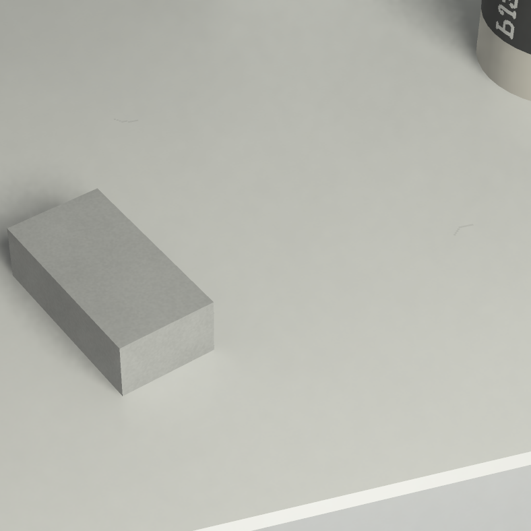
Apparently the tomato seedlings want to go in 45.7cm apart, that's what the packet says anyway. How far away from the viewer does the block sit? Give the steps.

Physical size ≈ 2.9 cm
Opposite edges: (64, 331), (156, 246)
Apparent size = √((156 − 64)² + (331 − 246)²) = 125 px
Focal length ≈ 1700 px
Distance from the camera = focal length × physical size ÷ apparent size = 1700 × 2.9 ÷ 125 = 39.4 cm
